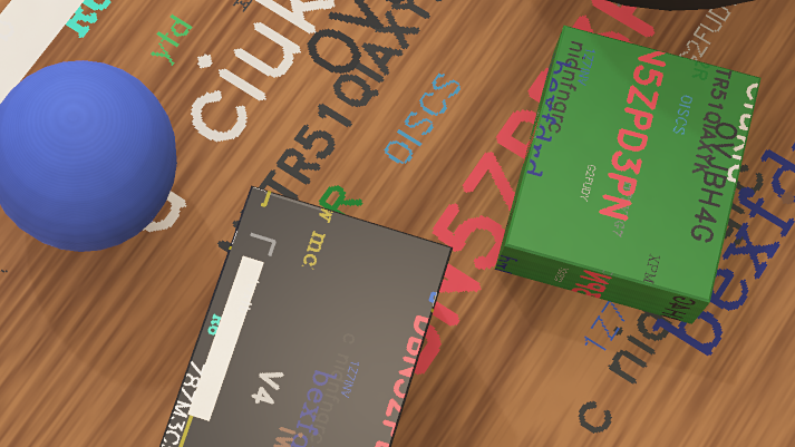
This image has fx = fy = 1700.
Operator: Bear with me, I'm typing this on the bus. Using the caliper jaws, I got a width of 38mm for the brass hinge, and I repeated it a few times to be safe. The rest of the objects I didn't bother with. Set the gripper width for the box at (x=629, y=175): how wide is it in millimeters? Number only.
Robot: 74
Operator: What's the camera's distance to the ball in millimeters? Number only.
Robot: 565
